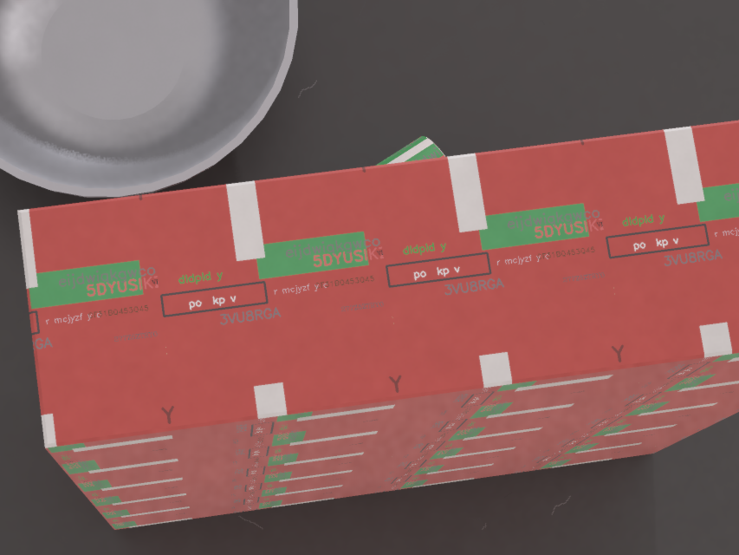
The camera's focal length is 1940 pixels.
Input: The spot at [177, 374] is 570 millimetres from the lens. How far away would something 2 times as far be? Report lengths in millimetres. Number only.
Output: 1140
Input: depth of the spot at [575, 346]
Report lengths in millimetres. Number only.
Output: 580
